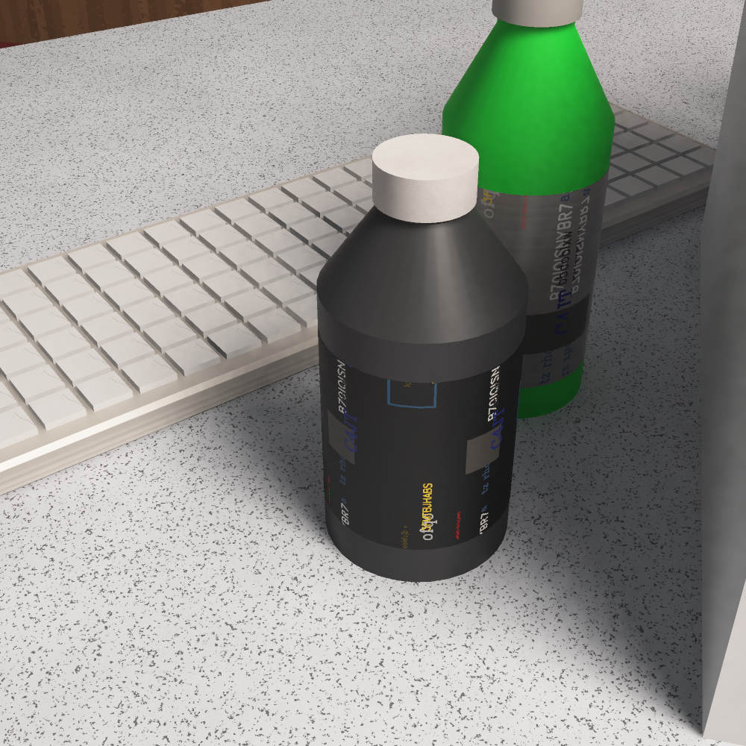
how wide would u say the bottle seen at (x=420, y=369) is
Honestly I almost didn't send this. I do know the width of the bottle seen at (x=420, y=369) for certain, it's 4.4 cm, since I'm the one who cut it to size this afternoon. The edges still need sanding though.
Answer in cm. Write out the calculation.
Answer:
Real size = 4.4 cm, as given
So the width is 4.4 cm.
